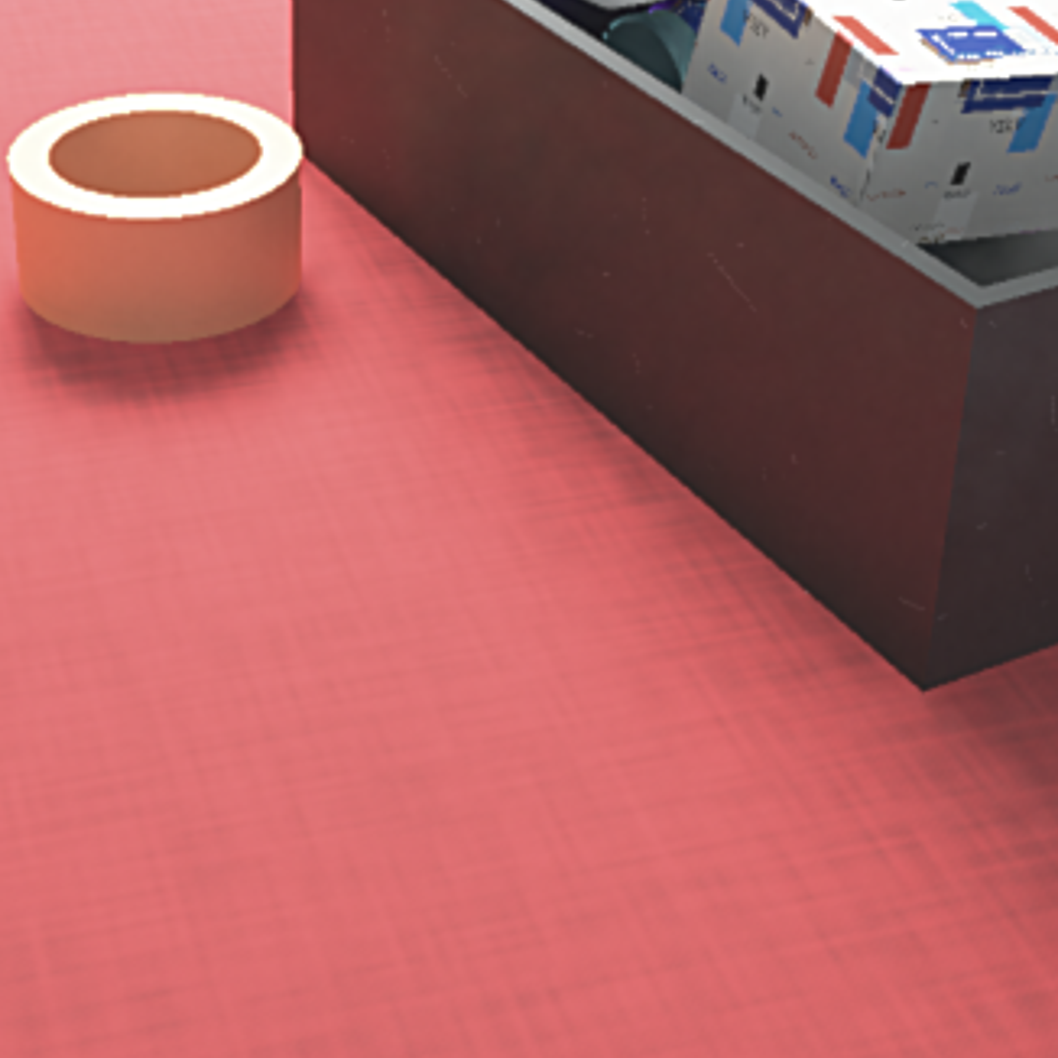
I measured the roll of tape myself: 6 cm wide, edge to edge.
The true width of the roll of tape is 6 cm.
